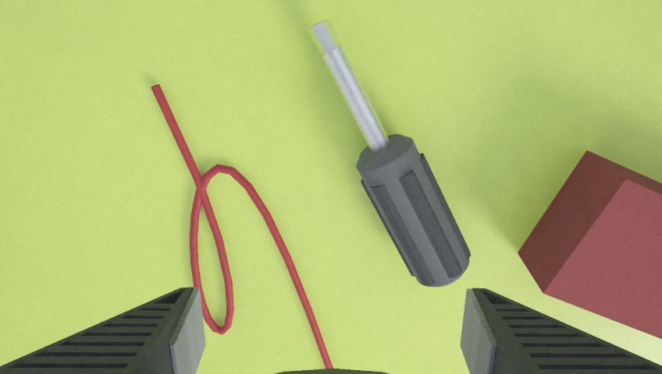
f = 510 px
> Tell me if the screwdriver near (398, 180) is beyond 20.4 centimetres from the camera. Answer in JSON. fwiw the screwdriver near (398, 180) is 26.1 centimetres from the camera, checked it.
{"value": true}
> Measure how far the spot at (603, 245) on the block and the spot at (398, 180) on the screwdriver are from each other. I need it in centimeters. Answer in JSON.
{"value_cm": 11.4}
